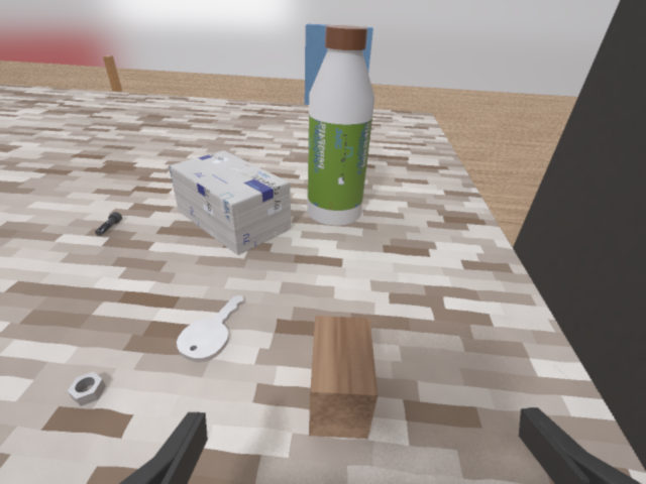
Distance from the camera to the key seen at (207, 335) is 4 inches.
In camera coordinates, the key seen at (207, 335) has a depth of 4 inches.
